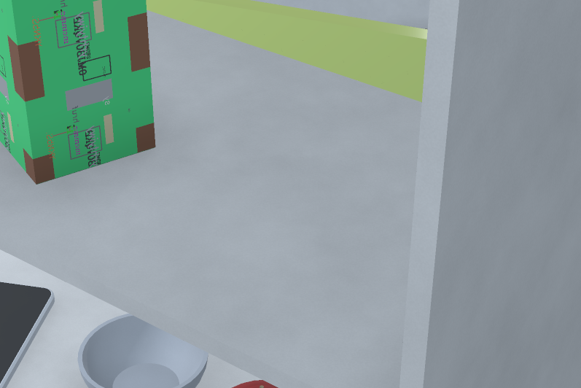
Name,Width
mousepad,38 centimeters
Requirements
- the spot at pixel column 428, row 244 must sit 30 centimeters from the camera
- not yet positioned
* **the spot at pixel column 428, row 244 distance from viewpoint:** 42 centimeters
